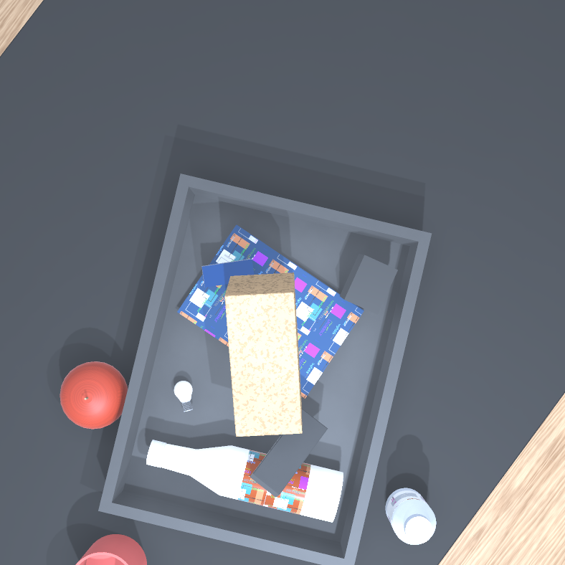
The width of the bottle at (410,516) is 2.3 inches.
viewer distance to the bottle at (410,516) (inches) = 48
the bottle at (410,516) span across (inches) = 2.3
